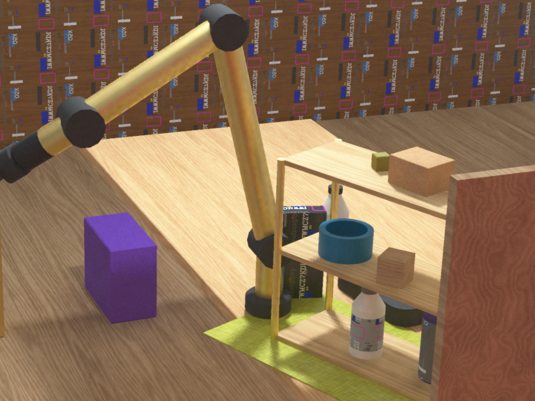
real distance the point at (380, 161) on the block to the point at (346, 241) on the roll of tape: 0.15 m
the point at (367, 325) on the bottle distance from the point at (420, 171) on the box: 0.33 m
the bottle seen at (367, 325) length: 0.13 m
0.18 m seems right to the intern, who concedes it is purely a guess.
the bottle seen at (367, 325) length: 0.13 m
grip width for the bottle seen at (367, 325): 0.06 m
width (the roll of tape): 0.1 m
